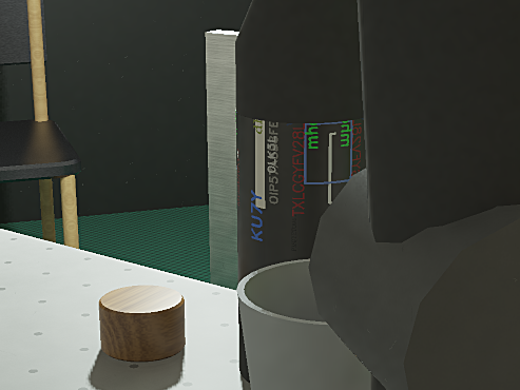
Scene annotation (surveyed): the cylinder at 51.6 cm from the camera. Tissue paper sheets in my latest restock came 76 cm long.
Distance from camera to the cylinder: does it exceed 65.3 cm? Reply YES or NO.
NO

